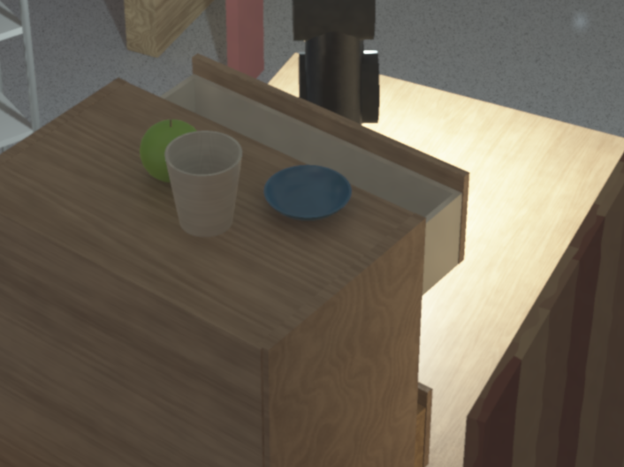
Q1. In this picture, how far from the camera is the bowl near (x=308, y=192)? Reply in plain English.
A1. Roughly 2.33 metres.

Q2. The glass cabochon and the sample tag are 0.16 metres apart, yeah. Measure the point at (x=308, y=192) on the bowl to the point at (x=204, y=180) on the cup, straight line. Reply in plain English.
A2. approx 0.17 metres

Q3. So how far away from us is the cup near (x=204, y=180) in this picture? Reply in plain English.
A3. Looks like 2.2 metres.

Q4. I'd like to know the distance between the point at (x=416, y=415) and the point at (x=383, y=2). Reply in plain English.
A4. Somewhere around 2.71 metres.

